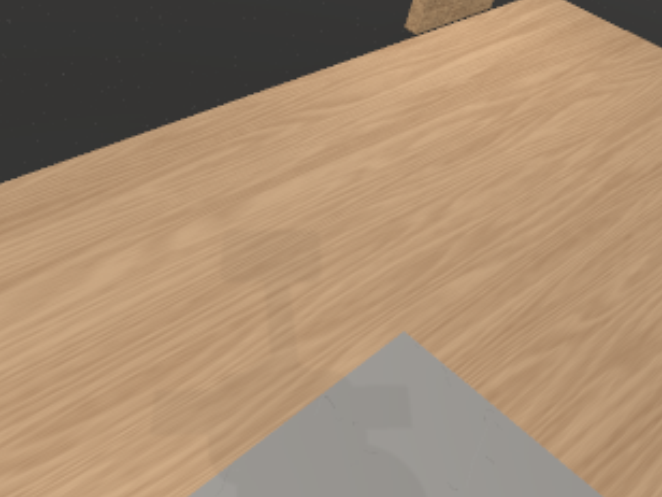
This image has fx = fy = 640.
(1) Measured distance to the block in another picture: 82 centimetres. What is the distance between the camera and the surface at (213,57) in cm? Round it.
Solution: 224 centimetres or so.
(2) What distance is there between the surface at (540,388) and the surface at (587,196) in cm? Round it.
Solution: It comes to 23 centimetres.
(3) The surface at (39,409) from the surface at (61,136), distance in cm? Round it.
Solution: About 163 centimetres apart.
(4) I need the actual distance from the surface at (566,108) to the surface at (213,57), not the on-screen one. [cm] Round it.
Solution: Somewhere around 176 centimetres.
